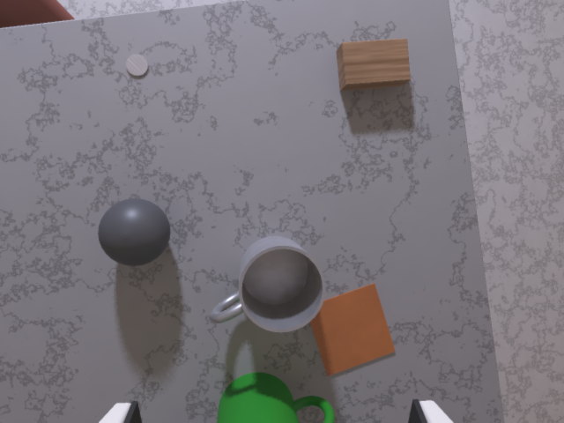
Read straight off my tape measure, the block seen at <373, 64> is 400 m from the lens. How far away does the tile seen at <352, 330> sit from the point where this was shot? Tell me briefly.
Roughly 439 millimeters from the viewpoint.
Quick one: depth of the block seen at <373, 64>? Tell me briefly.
It looks closer to 404 millimeters, so I'd double-check that 400 m.
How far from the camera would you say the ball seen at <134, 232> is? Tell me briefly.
About 348 millimeters from the camera.
